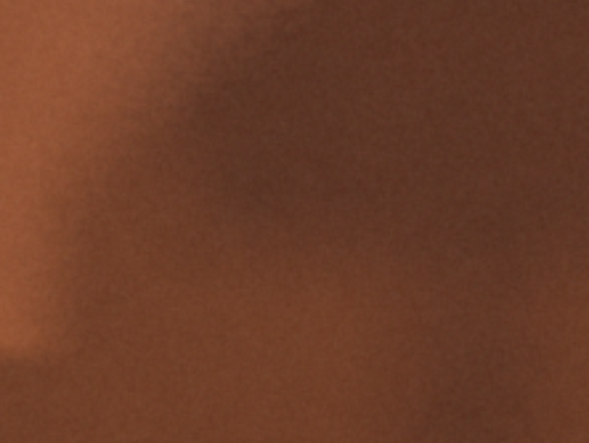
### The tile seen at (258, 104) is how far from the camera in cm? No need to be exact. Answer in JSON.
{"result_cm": 8}

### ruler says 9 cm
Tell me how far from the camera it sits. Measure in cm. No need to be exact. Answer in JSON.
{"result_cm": 9}

